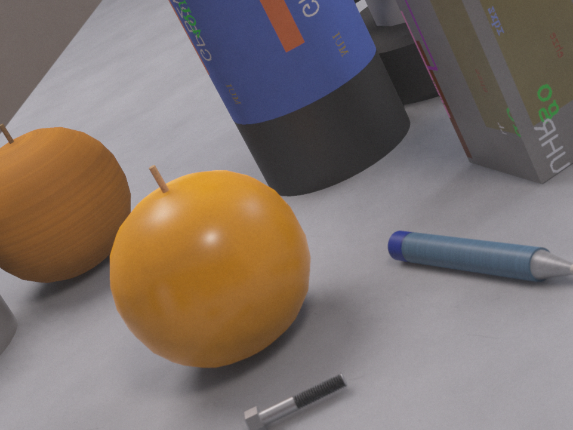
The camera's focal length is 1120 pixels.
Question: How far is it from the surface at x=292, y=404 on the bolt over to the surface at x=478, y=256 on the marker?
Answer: about 7.9 centimeters

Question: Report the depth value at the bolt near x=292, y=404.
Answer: about 35.2 centimeters

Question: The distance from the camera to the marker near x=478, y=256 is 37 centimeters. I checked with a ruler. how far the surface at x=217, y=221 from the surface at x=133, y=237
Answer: about 3.1 centimeters

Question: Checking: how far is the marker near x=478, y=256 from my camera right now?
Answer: 37 centimeters

